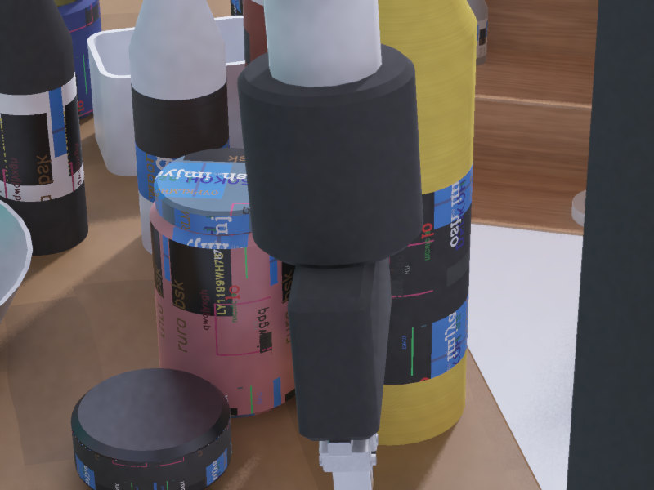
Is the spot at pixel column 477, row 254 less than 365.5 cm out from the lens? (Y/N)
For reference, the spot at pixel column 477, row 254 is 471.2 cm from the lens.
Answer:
N.
